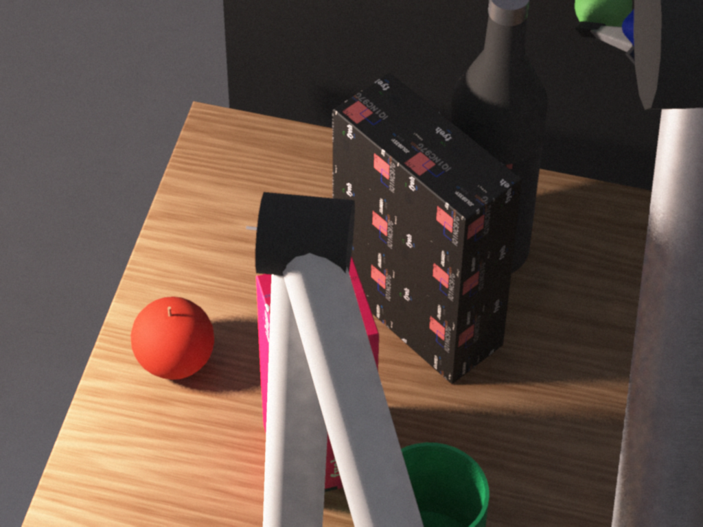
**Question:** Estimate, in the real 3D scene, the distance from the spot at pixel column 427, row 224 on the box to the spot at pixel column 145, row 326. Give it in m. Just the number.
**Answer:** 0.25

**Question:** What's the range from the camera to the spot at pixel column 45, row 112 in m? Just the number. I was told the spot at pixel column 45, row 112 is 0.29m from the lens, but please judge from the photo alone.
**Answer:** 3.05

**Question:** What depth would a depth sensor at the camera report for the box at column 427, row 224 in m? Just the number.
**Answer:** 1.57

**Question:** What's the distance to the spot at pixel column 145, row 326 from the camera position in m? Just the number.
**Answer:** 1.65

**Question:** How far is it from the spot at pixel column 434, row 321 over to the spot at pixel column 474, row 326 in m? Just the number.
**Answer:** 0.03

